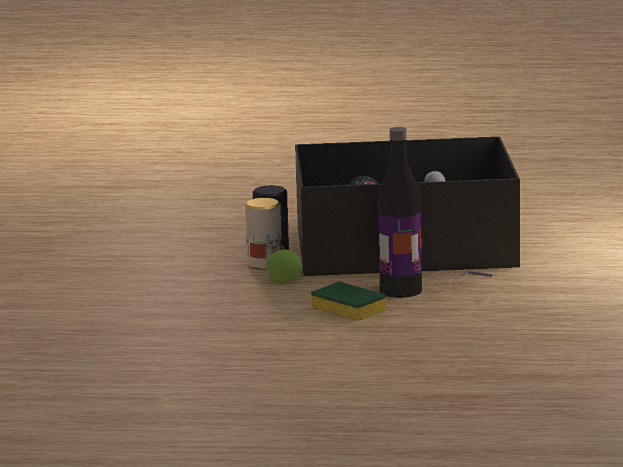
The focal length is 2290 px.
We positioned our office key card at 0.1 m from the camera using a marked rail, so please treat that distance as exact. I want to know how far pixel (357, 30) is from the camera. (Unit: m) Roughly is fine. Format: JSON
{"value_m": 6.2}
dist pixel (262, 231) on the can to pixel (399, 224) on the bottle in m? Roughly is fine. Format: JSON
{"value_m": 0.3}
